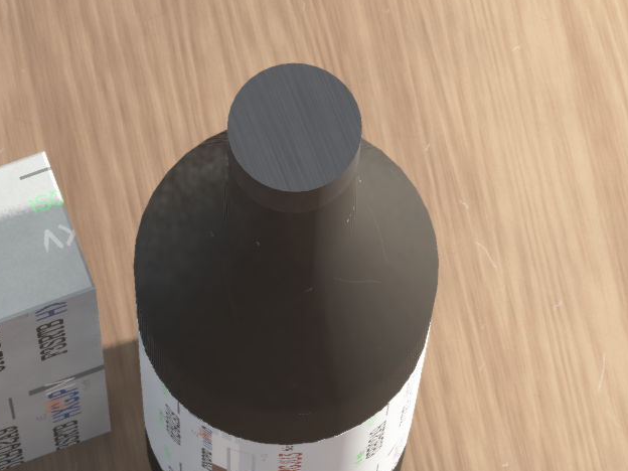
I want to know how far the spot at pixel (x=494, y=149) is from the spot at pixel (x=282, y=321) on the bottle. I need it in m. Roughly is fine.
0.25 metres
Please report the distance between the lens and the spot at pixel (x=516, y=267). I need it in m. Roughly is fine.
1.24 metres
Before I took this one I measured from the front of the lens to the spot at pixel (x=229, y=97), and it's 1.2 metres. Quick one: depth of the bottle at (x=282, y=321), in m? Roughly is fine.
0.96 metres
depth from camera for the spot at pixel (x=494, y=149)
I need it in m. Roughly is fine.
1.2 metres
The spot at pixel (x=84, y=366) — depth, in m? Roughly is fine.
1.09 metres
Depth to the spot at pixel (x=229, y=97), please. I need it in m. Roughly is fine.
1.2 metres
